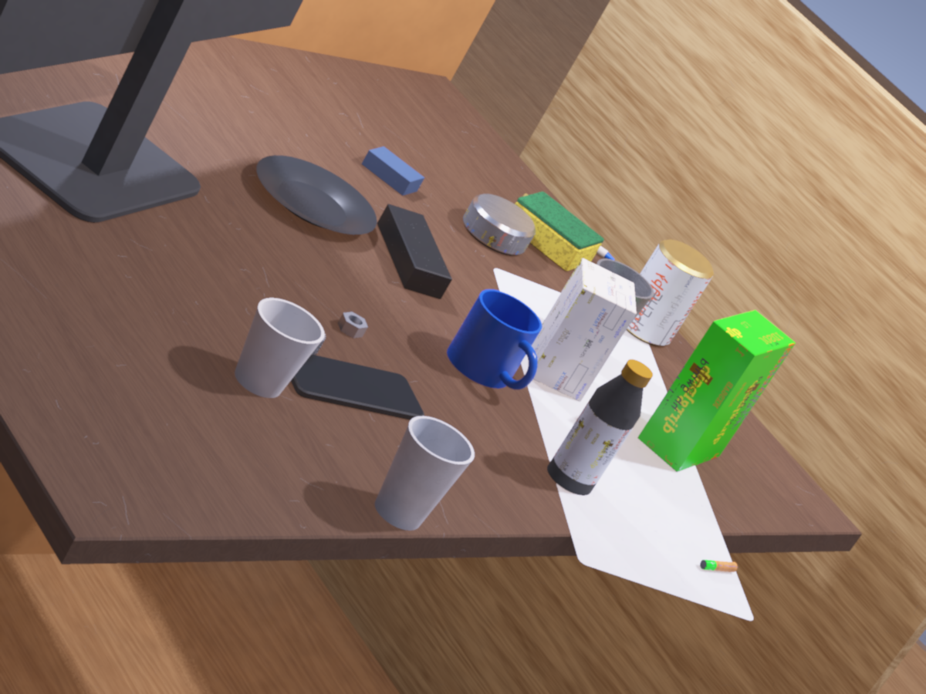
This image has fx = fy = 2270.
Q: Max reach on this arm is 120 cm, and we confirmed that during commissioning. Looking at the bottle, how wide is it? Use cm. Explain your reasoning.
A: Depth ≈ 227.9 cm
Edge pixels: (581, 411), (624, 439)
Size in the image = √((624 − 581)² + (439 − 411)²) = 51 px
True size = depth × size in the image / focal length = 227.9 × 51 / 2270 = 5.1 cm
